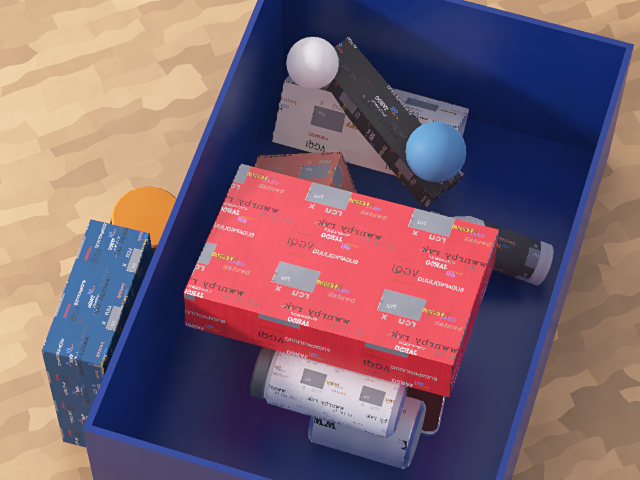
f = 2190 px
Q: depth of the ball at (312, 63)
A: 2.36 metres
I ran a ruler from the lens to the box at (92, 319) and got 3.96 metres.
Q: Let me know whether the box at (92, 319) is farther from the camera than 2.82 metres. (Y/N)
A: Y
